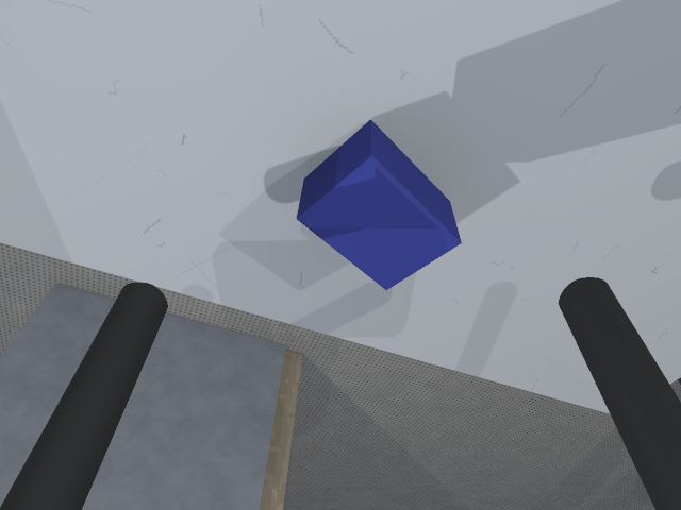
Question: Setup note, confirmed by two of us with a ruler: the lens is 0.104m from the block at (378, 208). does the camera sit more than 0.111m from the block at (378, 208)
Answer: no

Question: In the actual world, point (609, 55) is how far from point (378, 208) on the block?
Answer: about 0.063m

